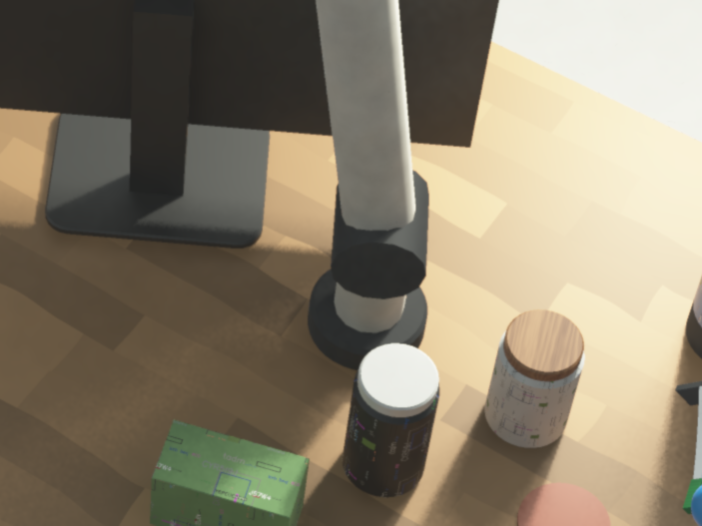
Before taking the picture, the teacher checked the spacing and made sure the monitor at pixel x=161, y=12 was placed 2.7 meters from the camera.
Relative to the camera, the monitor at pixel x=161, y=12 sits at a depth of 2.7 meters.
